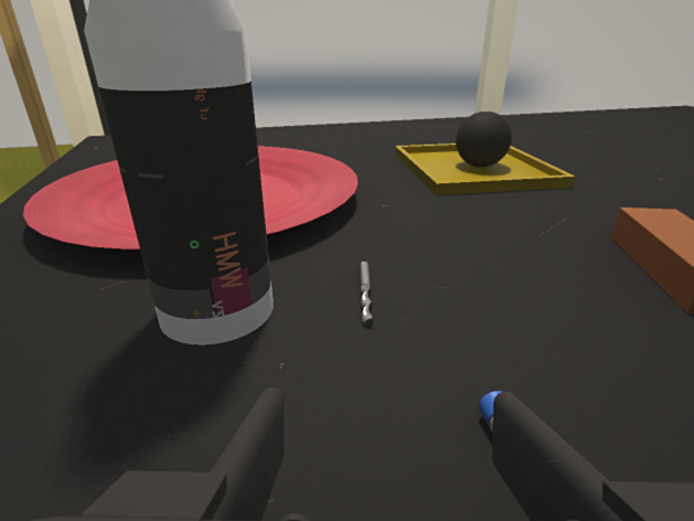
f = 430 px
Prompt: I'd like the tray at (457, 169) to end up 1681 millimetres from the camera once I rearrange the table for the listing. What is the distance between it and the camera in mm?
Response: About 456 millimeters

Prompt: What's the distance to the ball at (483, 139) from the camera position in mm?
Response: About 427 millimeters

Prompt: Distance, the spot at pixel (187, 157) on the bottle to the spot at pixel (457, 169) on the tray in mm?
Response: About 347 millimeters

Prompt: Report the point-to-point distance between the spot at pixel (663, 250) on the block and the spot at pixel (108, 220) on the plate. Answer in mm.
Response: About 374 millimeters

